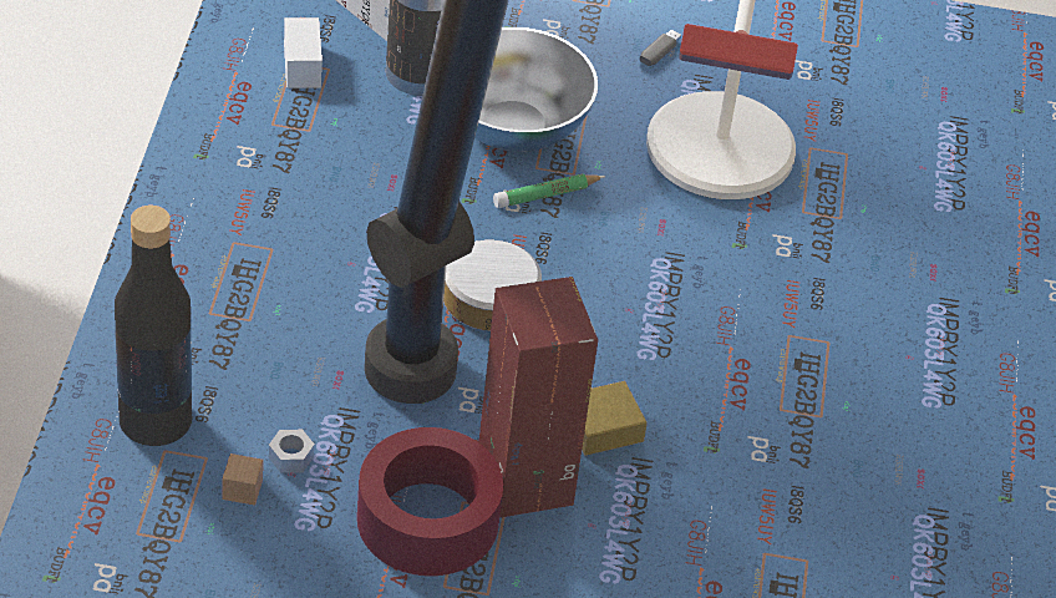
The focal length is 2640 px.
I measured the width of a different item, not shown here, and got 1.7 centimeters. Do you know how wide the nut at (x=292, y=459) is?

4 centimeters

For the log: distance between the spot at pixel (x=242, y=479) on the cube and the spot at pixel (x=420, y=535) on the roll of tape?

16 centimeters

